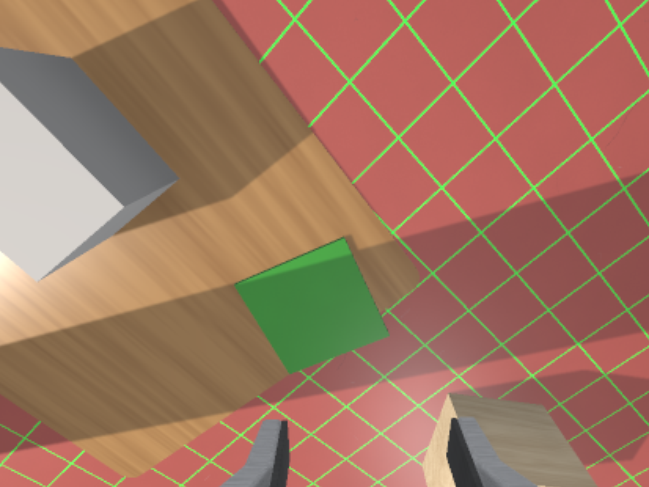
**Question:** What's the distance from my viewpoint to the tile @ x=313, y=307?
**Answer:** 187 mm.

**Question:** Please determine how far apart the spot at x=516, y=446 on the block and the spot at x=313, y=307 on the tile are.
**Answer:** 115 mm.

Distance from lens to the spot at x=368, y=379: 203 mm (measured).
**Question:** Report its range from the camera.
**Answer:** 203 mm.

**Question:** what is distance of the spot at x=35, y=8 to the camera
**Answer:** 156 mm.

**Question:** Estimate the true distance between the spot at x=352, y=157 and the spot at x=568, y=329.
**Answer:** 136 mm.

